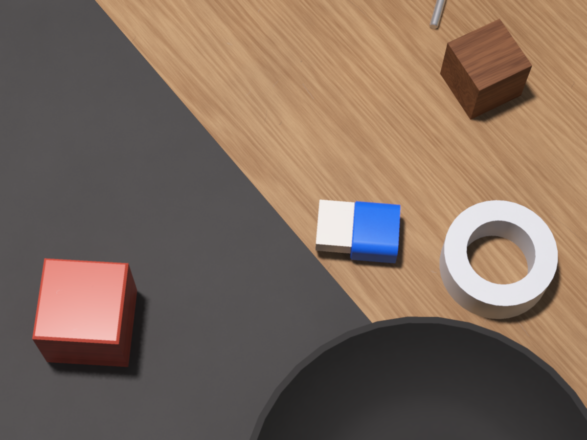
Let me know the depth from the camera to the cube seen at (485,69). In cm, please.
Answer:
58.2 cm
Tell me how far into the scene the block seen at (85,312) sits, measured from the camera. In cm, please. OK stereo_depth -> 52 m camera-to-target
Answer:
About 52.4 cm, going by the photo. Is 52 m a typo?
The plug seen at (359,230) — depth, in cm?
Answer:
56.3 cm
